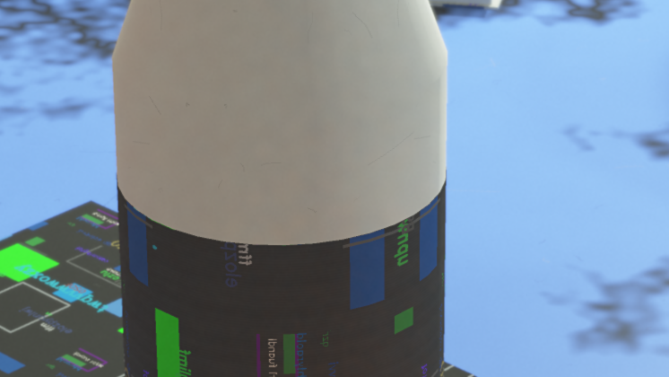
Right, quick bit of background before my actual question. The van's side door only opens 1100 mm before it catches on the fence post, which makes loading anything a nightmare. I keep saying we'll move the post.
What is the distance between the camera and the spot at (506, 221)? Somewhere near 772 mm.
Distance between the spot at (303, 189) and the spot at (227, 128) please I'd say 17 mm.
